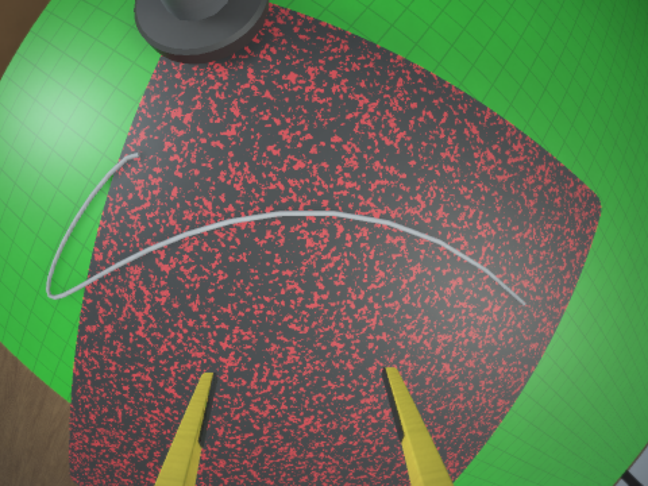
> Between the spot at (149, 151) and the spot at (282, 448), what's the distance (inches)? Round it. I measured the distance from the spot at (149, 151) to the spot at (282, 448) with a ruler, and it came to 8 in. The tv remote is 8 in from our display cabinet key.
8 in
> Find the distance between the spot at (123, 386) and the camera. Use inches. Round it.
7 in
